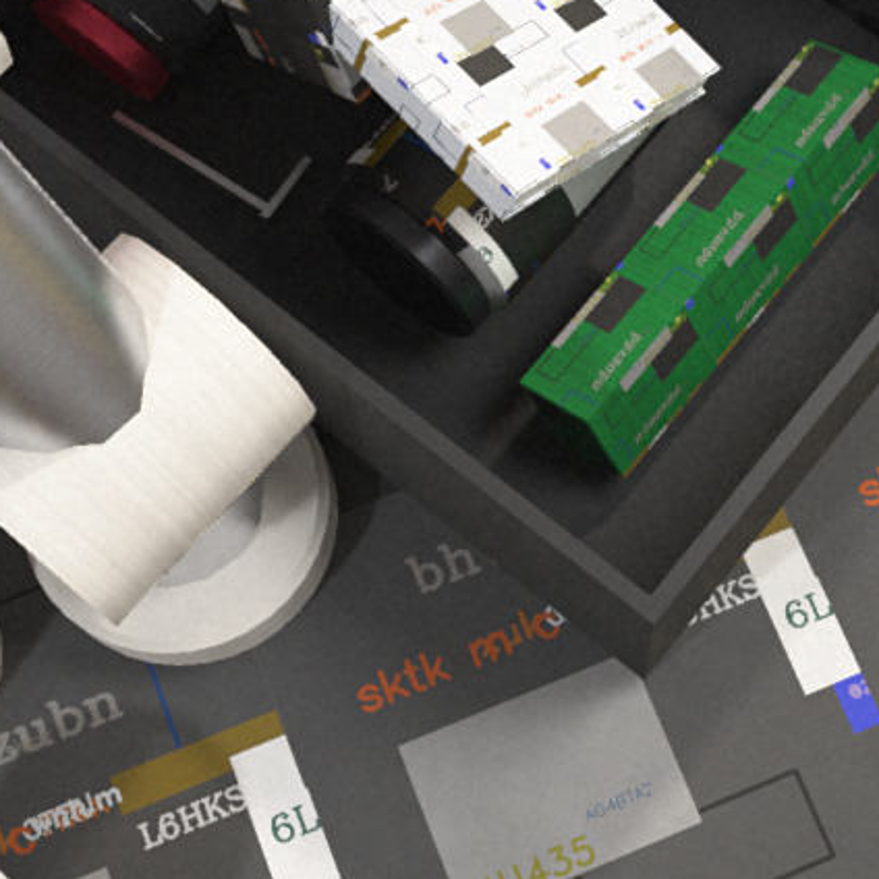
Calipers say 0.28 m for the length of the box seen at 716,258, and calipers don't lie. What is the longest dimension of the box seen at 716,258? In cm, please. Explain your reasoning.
Physical size = 28.0 cm (your figure)
So the length is 28.0 cm.
